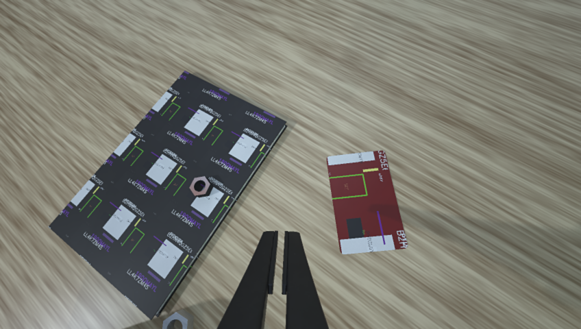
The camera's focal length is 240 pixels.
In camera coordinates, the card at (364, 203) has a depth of 20.7 cm.
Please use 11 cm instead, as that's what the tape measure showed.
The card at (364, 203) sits 11 cm from the camera.
